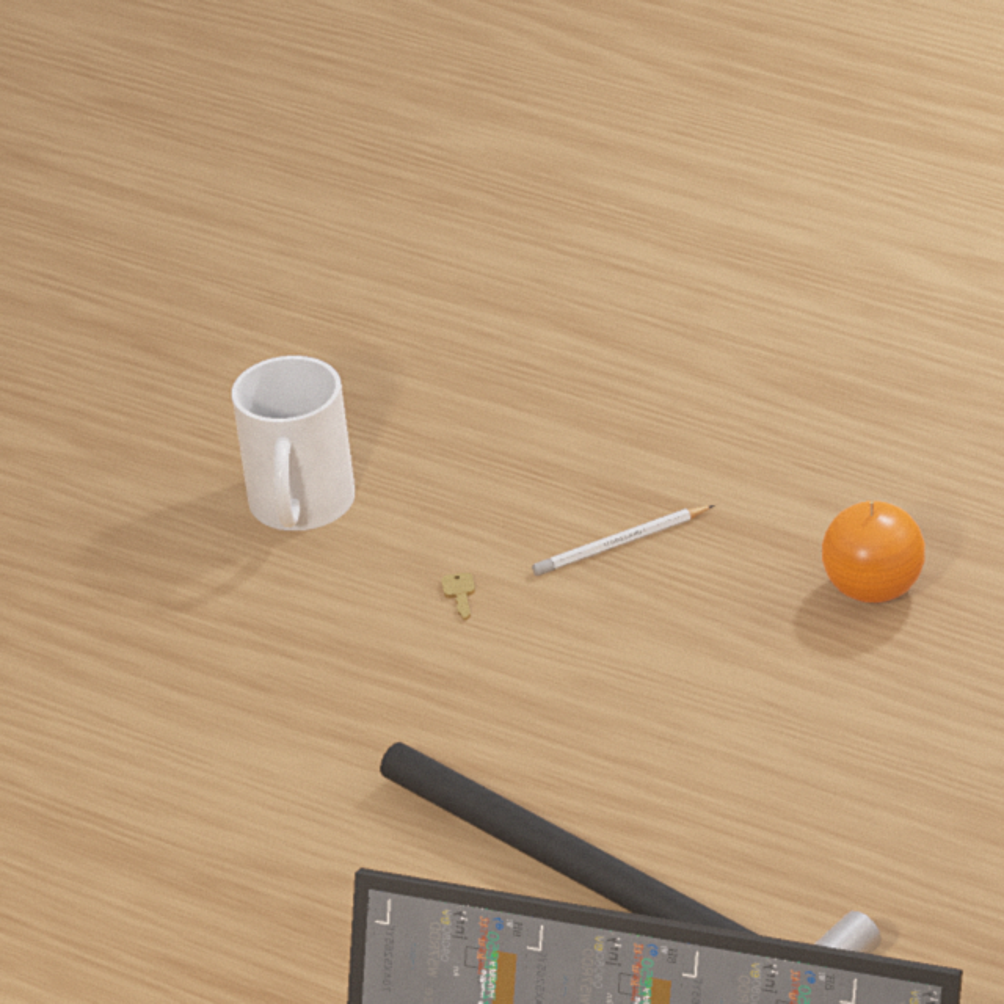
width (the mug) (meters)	0.07
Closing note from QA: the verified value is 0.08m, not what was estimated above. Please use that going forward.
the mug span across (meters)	0.08
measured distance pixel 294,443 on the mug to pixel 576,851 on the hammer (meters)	0.45
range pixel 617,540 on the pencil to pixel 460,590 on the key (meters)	0.12
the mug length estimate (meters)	0.13
